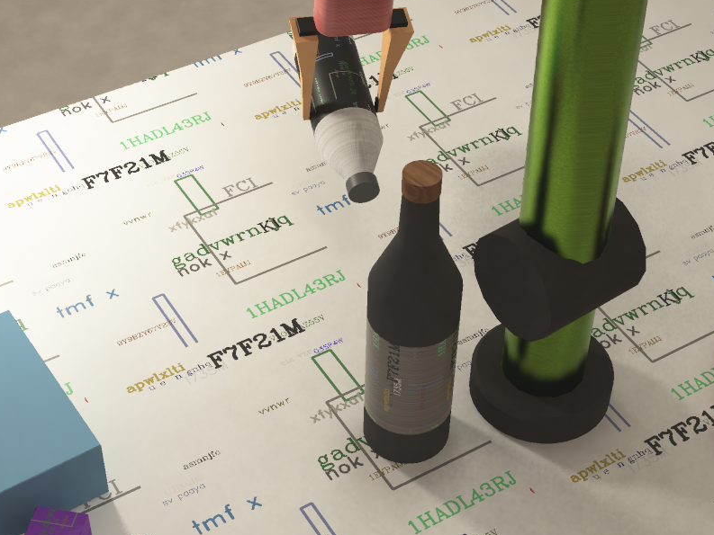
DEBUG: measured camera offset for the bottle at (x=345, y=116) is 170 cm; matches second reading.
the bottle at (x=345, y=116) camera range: 170 cm.
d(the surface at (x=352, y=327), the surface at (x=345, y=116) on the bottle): 24.5 cm.
